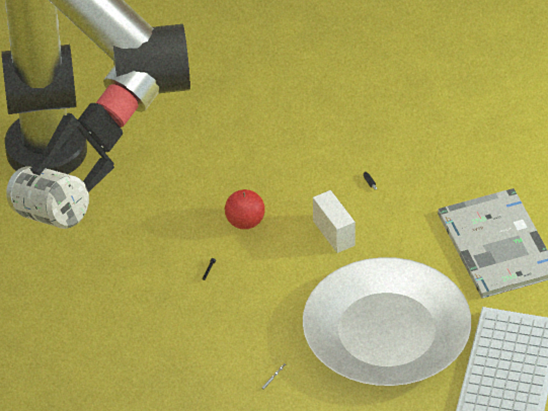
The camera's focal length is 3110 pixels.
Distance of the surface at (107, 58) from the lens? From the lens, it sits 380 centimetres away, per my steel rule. 380 centimetres
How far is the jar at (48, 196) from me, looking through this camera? ~332 centimetres
